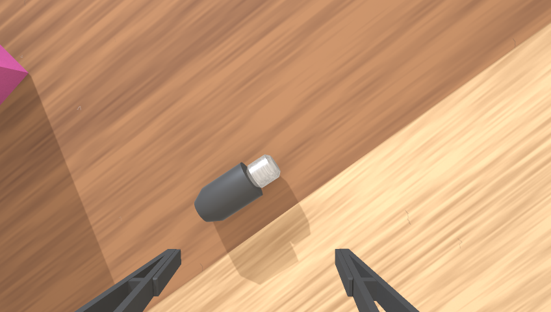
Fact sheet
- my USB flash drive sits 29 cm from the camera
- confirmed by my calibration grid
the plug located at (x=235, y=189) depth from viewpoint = 15 cm.
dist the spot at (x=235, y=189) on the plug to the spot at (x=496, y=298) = 15 cm.
